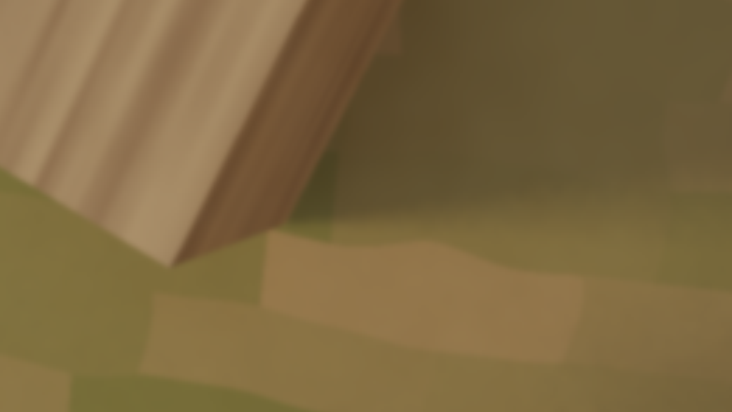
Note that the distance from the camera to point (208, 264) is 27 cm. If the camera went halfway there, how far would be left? 13.5 cm
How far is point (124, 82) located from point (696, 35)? 13.5 cm
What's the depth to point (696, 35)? 24.5 cm
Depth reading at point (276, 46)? 17.9 cm
